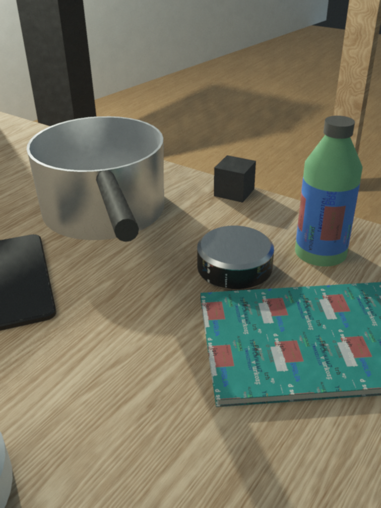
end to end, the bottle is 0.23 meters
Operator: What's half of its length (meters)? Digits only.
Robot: 0.115
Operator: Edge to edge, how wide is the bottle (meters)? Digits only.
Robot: 0.08
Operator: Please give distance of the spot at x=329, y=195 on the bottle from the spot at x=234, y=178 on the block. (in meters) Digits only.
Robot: 0.255
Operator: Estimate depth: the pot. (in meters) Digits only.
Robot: 0.883
